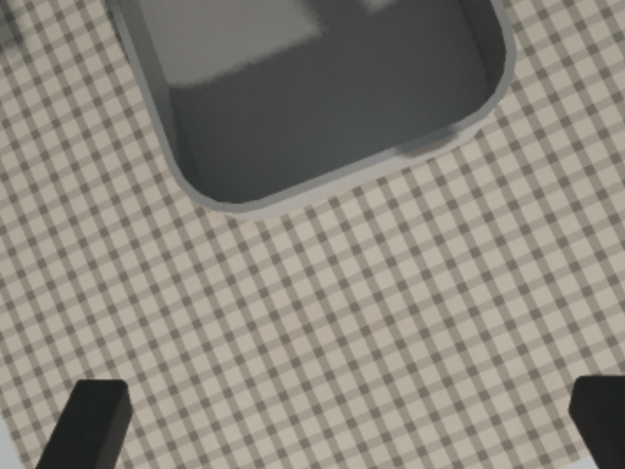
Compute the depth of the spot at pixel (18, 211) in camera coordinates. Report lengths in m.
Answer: 0.247 m.
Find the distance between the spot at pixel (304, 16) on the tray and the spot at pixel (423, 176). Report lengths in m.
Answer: 0.072 m.
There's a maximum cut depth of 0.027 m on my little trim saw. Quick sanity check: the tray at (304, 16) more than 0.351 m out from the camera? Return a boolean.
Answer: False
